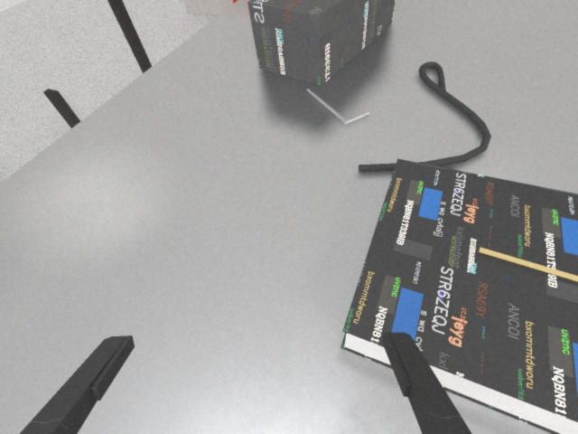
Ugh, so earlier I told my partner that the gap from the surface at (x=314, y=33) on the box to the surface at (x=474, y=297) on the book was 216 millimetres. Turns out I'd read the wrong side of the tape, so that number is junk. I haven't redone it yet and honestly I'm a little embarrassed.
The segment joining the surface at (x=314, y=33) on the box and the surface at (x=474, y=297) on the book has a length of 291 millimetres.
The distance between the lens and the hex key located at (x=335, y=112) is 325 millimetres.
